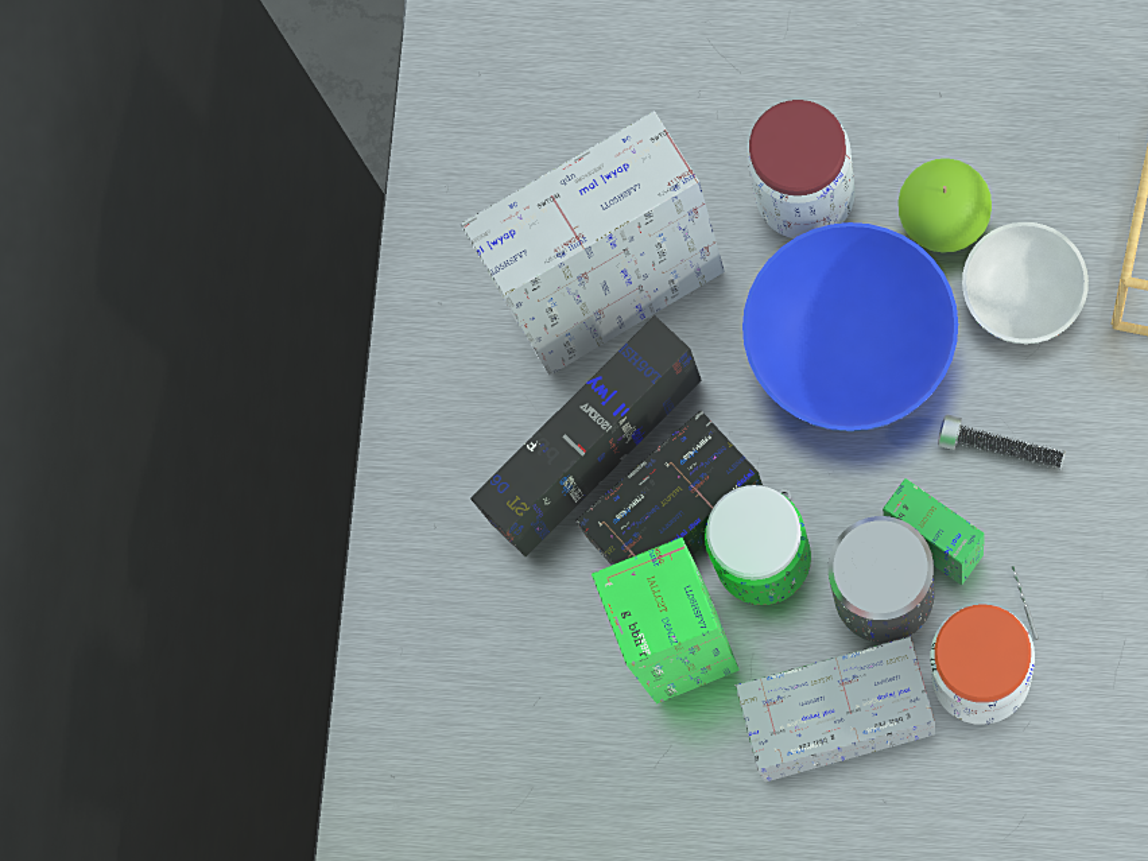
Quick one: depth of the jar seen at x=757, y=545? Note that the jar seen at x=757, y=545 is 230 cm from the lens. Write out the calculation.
Distance from the camera = 230.0 cm (from the question)
There's nothing to calculate: the depth is 230.0 cm.
